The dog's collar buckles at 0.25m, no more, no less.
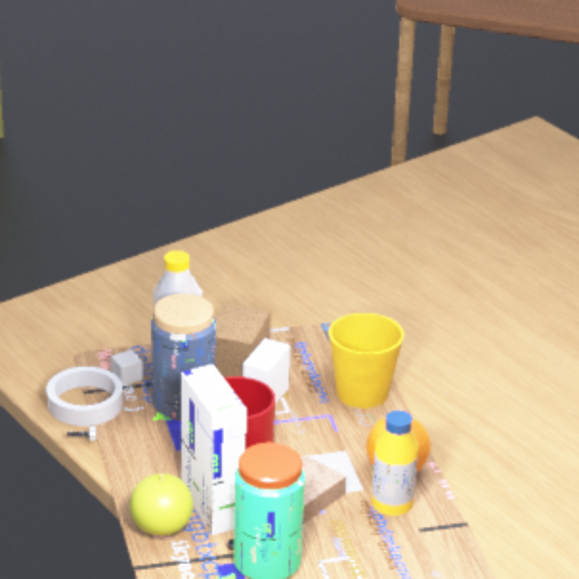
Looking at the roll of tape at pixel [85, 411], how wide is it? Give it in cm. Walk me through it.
Distance ≈ 242.3 cm
Edge pixels: (48, 396), (121, 396)
Apparent span = 121 - 48 = 73 px
Focal length ≈ 1970 px
True span = distance × apparent span / focal length = 242.3 × 73 / 1970 = 9.0 cm
